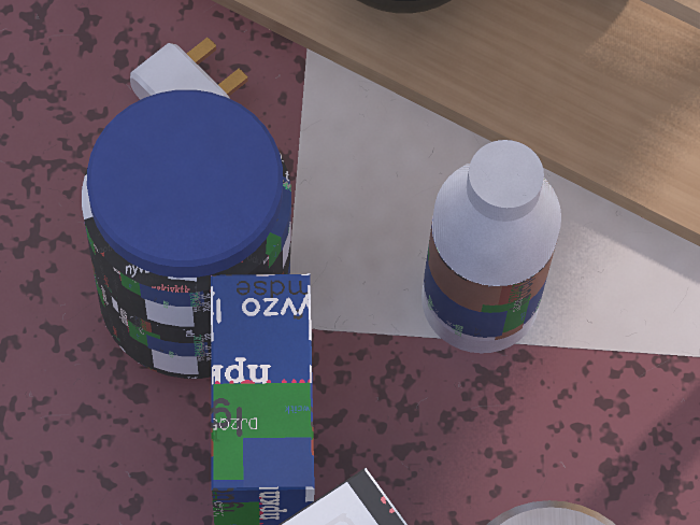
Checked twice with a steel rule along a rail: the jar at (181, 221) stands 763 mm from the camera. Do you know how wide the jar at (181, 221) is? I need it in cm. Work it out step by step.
Distance from the camera ≈ 76.3 cm (given)
Endpoints: (87, 233), (290, 233)
Size in the image = 290 − 87 = 203 px
Focal length ≈ 2350 px
Actual size = distance from the camera × size in the image / focal length = 76.3 × 203 / 2350 = 6.6 cm
